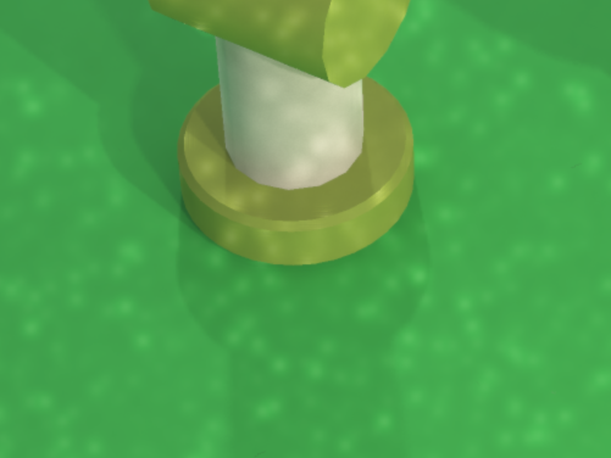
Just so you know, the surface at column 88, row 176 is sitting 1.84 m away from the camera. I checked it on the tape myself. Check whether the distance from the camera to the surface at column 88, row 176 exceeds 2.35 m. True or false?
False.
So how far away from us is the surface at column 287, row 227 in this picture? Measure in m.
1.75
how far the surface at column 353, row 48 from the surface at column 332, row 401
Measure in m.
0.23
